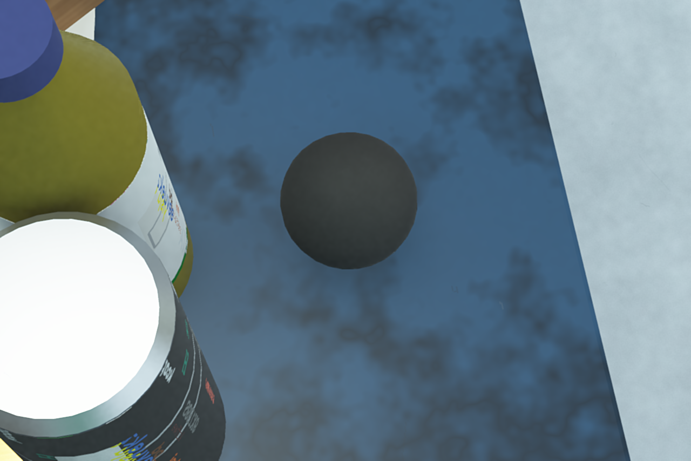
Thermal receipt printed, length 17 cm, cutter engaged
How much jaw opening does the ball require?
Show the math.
Depth ≈ 52.1 cm
Opposite edges: (280, 200), (417, 200)
Size in the image = 417 - 280 = 137 px
Focal length ≈ 1510 px
True size = depth × size in the image / focal length = 52.1 × 137 / 1510 = 4.7 cm
